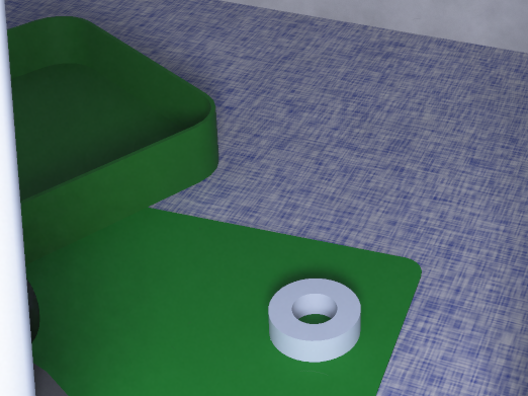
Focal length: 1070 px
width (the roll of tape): 2.5 in
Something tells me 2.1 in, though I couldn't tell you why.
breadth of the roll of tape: 2.5 in
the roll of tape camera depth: 28.8 in
